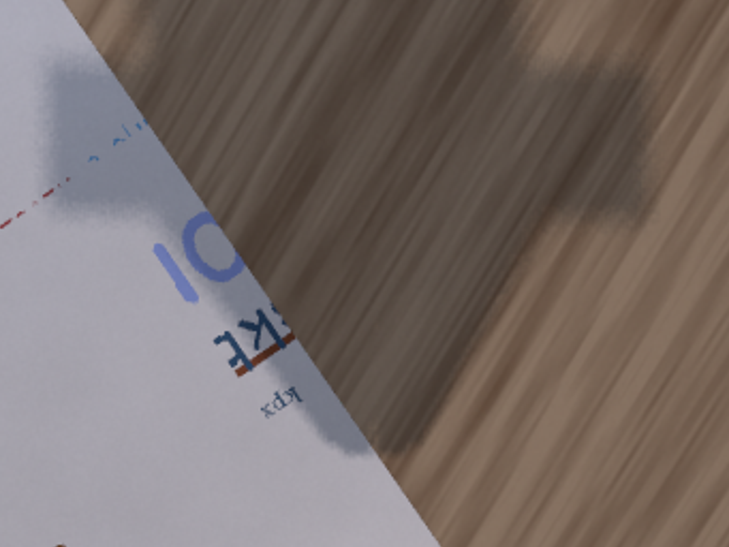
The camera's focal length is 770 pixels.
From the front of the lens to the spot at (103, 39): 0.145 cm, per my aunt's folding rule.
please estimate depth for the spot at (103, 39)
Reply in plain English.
I think there's been a mix-up: it looks like 0.145 metres, not 0.145 cm.

